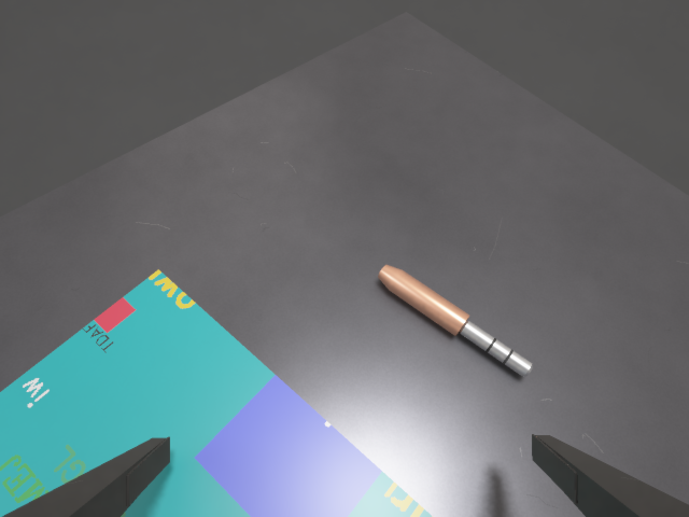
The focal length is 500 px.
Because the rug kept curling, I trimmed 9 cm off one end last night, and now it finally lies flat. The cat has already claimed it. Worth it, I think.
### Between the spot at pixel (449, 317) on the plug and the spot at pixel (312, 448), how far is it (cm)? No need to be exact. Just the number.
7

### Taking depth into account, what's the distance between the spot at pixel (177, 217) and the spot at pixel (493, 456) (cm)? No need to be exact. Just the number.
16

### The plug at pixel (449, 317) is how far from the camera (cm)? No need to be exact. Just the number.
20

